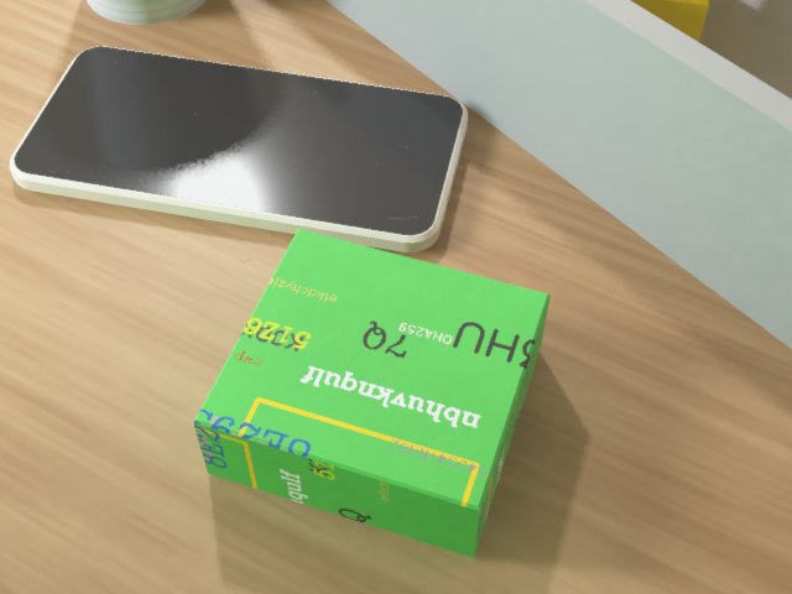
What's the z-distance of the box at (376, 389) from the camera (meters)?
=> About 0.291 metres
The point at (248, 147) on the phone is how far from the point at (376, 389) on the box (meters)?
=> About 0.13 metres
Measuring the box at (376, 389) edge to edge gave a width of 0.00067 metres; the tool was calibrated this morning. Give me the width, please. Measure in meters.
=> Roughly 0.082 metres. The 0.00067 metres figure must have the wrong number or unit.
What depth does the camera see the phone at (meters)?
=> About 0.381 metres
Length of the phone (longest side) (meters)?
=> About 0.158 metres
